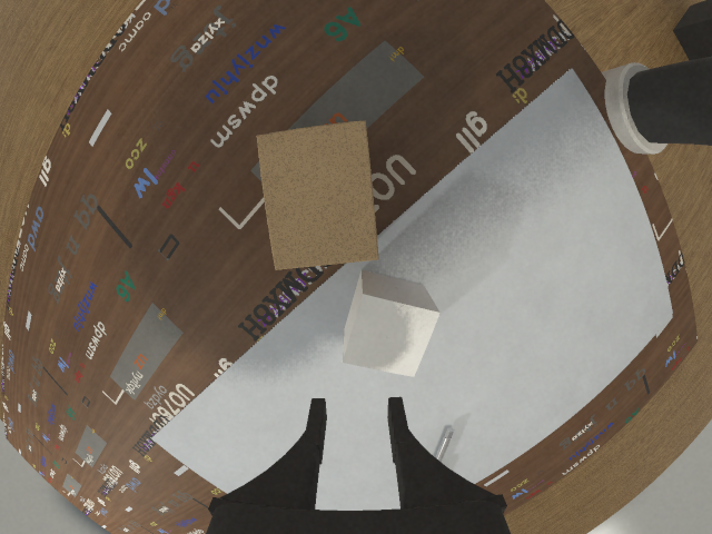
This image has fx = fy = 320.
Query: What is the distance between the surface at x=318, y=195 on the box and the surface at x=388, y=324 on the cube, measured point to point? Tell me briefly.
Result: 0.091 m
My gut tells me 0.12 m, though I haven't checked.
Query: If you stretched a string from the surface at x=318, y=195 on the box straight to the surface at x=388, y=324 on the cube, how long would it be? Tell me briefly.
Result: That's roughly 0.091 m.
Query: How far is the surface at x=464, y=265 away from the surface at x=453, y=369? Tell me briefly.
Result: About 0.099 m, straight-line.
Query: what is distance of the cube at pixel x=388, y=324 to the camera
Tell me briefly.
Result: Maybe 0.2 m.
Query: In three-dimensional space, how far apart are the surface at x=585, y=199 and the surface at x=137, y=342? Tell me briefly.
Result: Roughly 0.451 m in a straight line.
